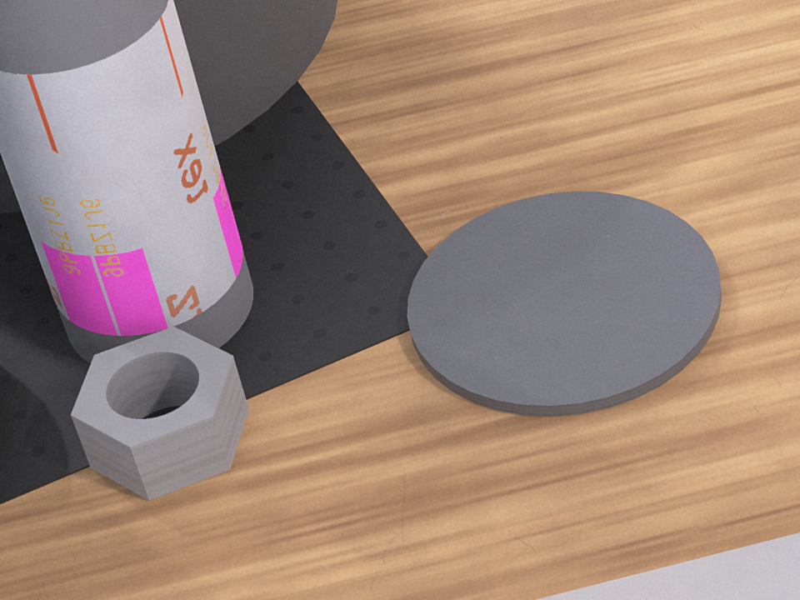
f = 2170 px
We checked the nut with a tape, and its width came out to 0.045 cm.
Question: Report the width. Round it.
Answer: 0.045 cm can't be right. It looks like about 4 cm.

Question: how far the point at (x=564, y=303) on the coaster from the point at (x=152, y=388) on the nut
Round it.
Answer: 11 cm

